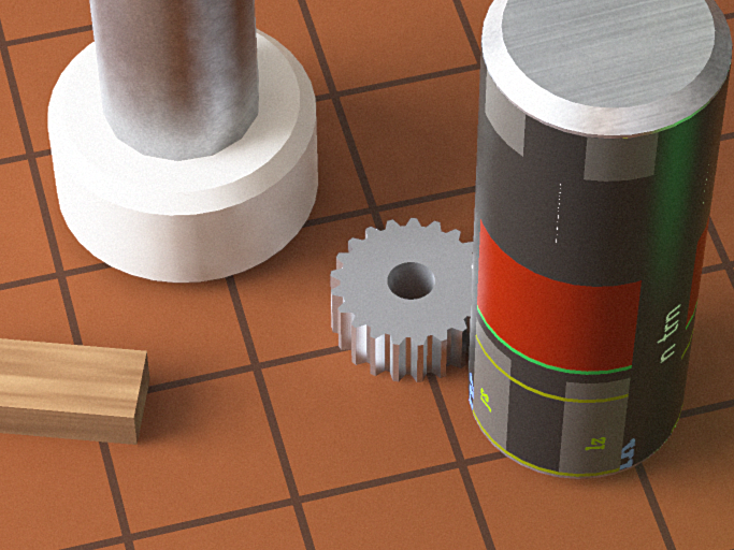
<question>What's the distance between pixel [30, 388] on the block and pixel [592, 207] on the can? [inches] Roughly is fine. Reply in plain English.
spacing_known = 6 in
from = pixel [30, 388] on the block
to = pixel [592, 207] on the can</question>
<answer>Going straight from pixel [30, 388] on the block to pixel [592, 207] on the can covers 6 in.</answer>
